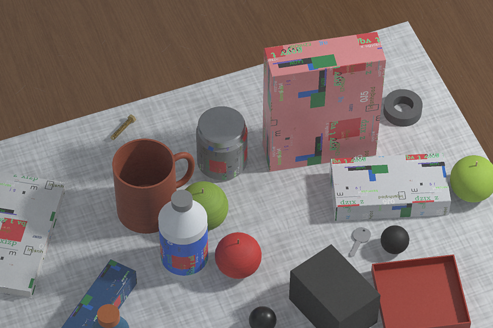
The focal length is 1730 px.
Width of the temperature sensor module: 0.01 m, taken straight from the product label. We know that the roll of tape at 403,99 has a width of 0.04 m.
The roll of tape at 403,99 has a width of 0.04 m.
